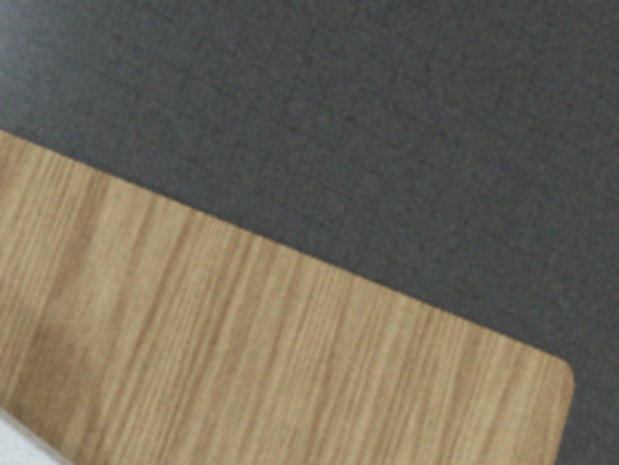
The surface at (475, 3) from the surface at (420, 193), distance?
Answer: about 0.09 m
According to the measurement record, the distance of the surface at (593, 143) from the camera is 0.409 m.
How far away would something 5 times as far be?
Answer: 2.045 m
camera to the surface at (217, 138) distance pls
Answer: about 0.287 m
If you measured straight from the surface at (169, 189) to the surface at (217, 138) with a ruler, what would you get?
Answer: about 0.027 m
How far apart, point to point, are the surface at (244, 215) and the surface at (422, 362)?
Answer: about 0.111 m
